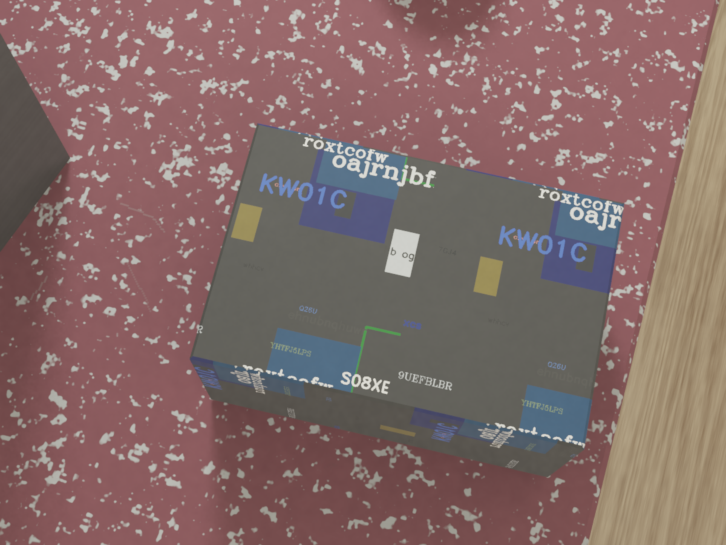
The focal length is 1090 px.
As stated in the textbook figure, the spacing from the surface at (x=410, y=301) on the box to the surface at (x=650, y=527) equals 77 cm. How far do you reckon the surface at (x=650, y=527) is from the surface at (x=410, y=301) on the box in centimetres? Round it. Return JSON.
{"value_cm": 77}
